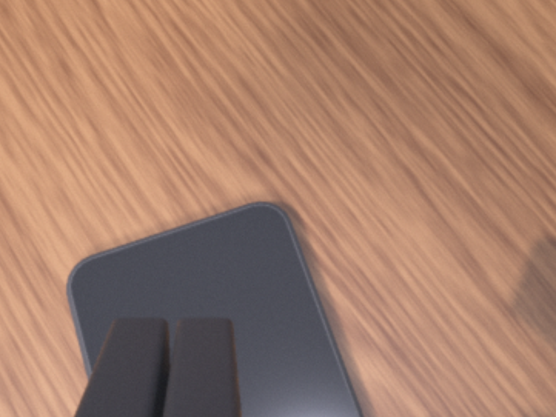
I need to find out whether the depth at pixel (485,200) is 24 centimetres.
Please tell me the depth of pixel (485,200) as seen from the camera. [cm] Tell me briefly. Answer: 27.8 centimetres, roughly.
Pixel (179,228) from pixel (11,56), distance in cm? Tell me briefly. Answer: roughly 9.6 centimetres
